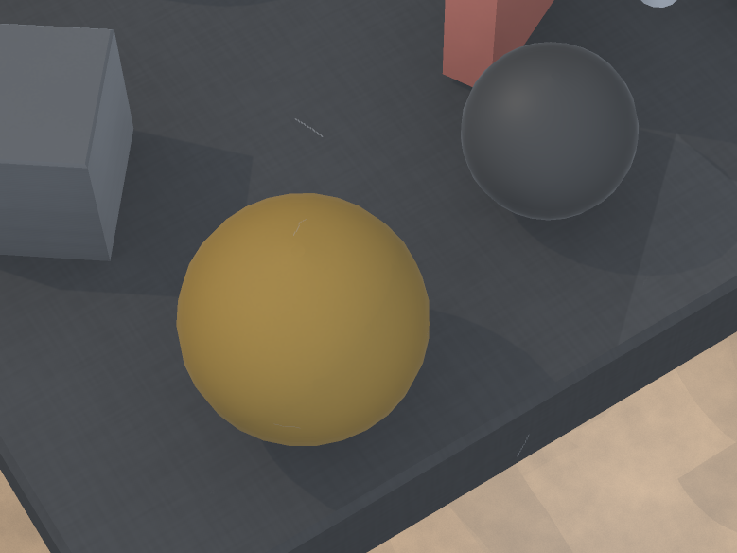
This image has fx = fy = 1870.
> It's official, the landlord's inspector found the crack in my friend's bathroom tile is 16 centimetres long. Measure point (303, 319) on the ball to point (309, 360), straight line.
0.9 centimetres
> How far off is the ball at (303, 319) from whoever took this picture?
39.1 centimetres
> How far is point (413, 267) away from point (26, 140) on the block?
9.6 centimetres
